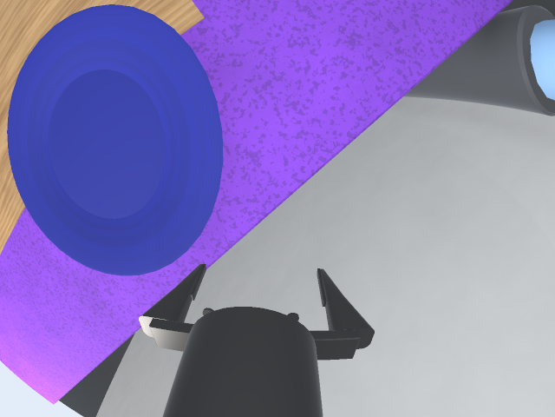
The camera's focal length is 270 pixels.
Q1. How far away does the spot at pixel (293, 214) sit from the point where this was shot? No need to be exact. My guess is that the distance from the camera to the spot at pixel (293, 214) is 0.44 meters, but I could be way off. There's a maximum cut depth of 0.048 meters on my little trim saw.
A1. It's about 0.53 meters away.

